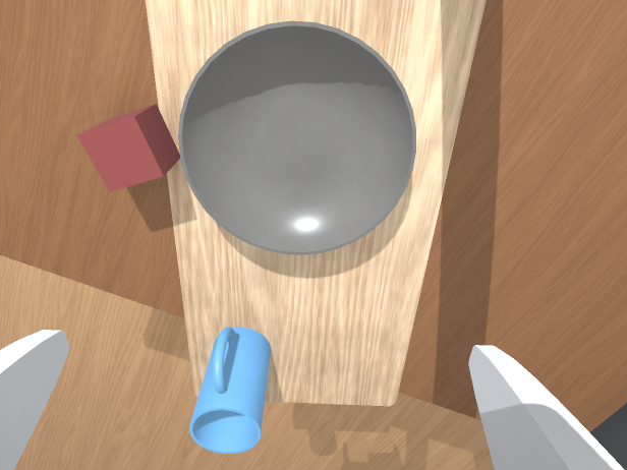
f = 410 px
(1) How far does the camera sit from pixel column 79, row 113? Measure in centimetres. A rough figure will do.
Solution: ~35 centimeters.
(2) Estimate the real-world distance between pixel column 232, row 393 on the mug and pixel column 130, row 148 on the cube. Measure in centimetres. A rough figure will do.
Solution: ~24 centimeters.
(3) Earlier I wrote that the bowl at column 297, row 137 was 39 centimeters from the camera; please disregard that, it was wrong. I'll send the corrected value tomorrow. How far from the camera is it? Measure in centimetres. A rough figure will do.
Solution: ~36 centimeters.
